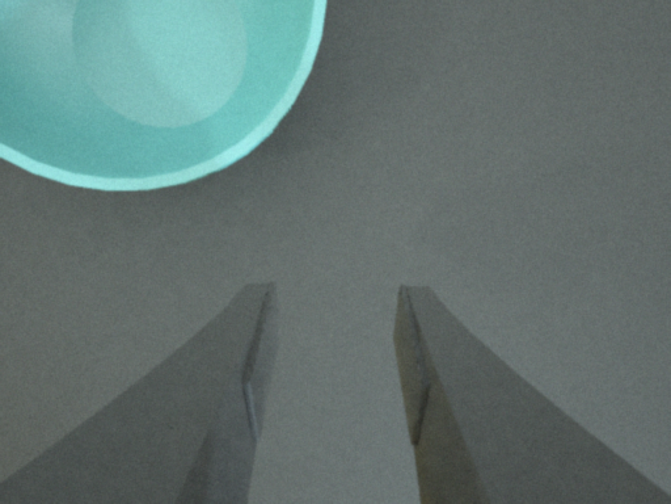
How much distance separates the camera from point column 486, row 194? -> Roughly 14.5 centimeters from the viewpoint.
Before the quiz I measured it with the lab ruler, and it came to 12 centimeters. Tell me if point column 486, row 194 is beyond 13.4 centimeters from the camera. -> Nope
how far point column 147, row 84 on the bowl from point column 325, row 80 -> Straight line: 5.1 centimeters.
